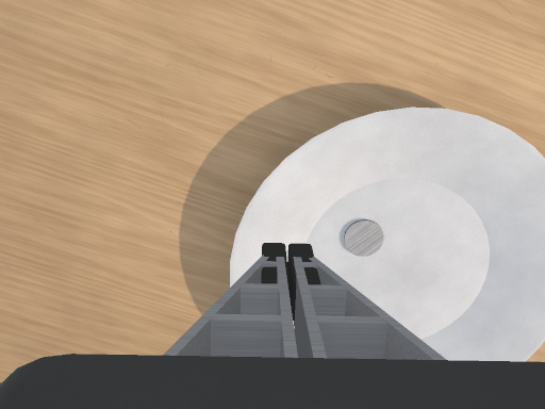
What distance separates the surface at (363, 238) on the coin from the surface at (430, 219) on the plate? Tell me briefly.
approx 43mm

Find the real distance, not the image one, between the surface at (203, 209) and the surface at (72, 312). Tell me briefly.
Around 124mm.

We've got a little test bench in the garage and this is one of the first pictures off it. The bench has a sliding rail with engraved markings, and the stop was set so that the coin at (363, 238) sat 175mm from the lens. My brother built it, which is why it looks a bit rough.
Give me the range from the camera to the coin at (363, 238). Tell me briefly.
The camera is 175mm from the coin at (363, 238).

